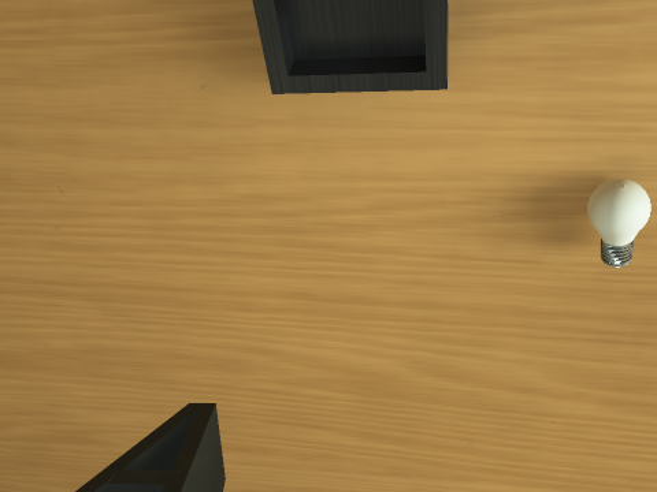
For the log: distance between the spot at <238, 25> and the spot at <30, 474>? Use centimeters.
41.6
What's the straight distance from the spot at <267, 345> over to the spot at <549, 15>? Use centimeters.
21.4
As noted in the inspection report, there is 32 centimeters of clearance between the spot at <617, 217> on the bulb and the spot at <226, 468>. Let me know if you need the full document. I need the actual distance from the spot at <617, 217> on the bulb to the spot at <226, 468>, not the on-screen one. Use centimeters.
32
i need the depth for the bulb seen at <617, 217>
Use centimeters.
23.5
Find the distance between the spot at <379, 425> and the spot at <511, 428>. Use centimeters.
7.4
